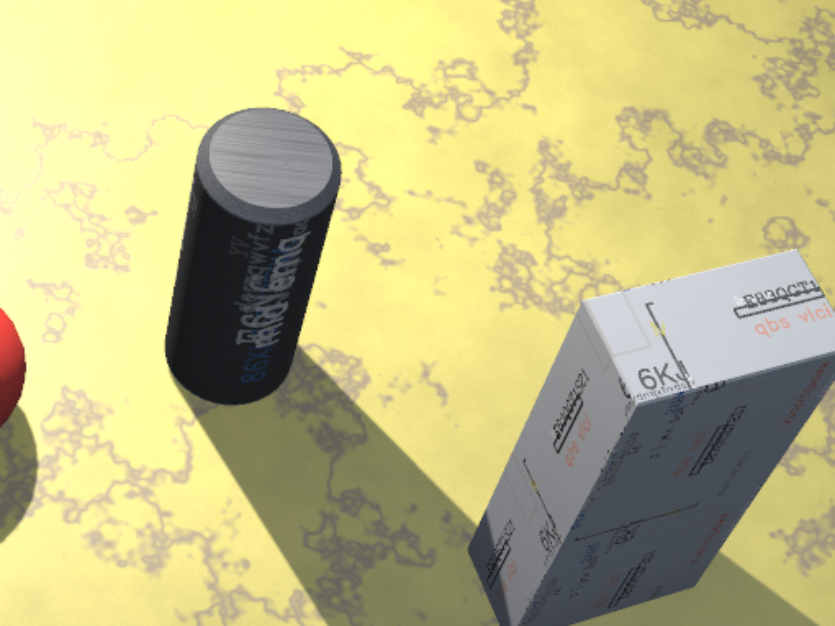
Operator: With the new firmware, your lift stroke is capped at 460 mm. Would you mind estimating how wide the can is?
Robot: 51 mm
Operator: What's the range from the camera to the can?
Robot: 704 mm
